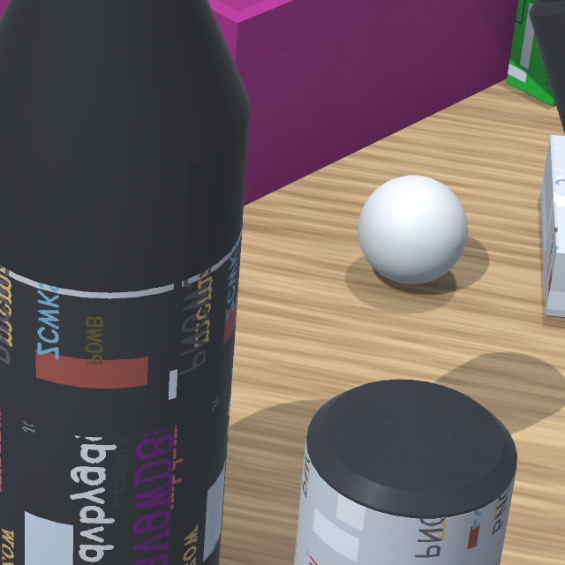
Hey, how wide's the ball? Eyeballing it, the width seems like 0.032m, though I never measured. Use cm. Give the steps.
Depth ≈ 77.9 cm
Opposite edges: (374, 268), (451, 191)
Span in the image = sqrt((451 - 374)^2 + (268 - 191)^2) = 109 px
Focal length ≈ 2010 px
Real span = depth * span in the image / focal length = 77.9 * 109 / 2010 = 4.2 cm
